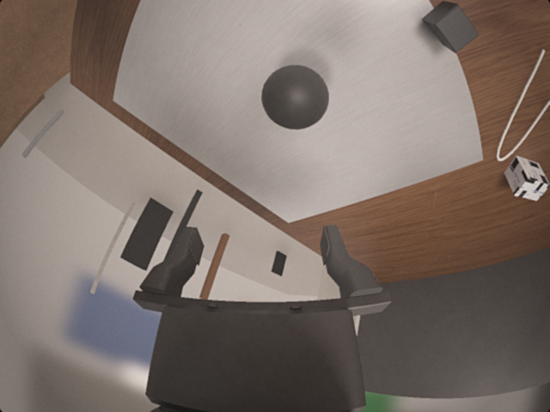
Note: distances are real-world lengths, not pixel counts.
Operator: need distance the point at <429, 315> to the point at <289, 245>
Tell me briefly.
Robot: 213.9 cm or so.
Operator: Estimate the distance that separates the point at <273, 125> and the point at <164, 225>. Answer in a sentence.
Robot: I get 272.9 cm.
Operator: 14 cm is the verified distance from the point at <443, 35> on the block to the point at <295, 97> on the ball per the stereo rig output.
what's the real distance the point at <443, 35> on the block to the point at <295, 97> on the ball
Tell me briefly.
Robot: Straight line: 14 cm.
